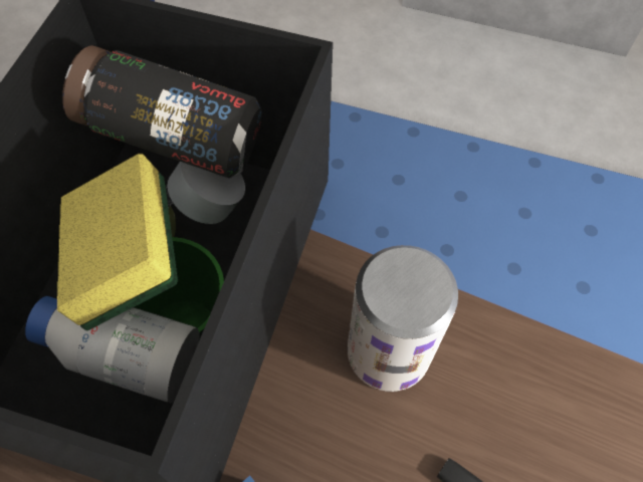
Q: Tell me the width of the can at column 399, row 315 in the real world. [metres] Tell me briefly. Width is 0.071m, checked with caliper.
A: 0.071m
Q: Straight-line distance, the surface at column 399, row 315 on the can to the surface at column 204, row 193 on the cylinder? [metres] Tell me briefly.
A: Straight line: 0.193m.
